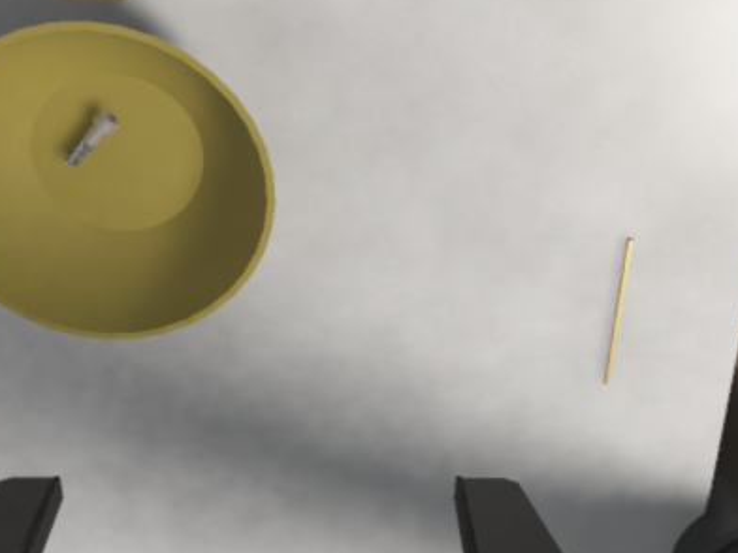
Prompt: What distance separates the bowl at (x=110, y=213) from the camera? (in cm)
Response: Approximately 36.4 cm

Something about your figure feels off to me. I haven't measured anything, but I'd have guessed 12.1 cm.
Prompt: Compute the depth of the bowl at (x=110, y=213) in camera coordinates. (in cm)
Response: Approximately 36.4 cm

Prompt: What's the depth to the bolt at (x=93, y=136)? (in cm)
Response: Approximately 33.8 cm

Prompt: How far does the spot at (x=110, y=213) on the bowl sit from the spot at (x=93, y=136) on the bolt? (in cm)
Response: Approximately 3.8 cm

